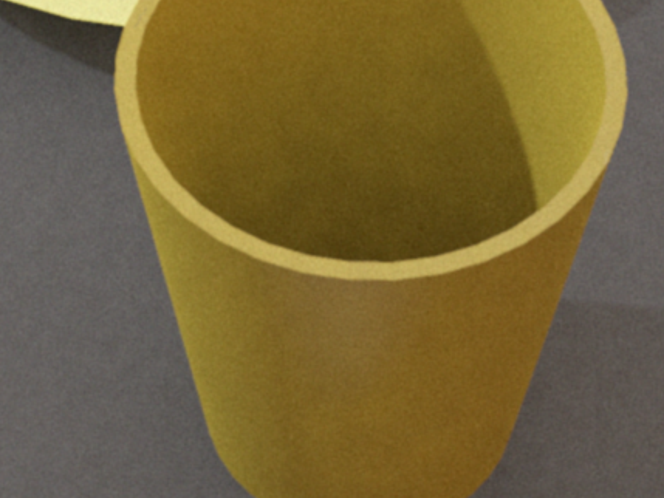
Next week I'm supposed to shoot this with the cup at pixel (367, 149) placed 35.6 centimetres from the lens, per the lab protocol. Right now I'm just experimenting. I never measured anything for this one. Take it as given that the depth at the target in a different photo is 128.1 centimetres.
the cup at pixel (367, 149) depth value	50.1 centimetres
